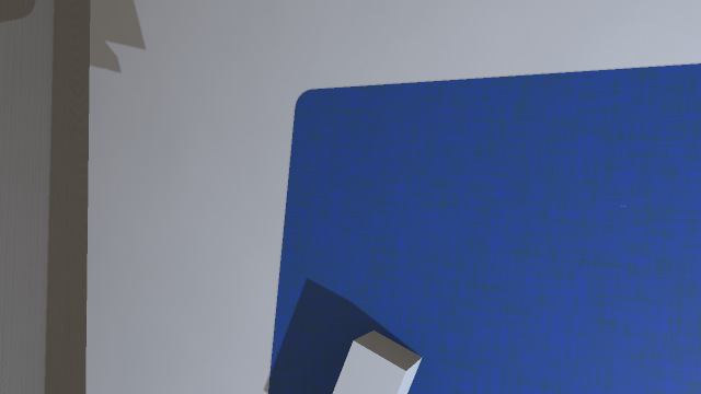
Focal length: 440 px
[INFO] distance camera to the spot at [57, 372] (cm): 57
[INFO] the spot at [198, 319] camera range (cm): 28
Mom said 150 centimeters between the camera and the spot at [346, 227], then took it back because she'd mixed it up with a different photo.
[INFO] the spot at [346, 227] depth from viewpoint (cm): 24
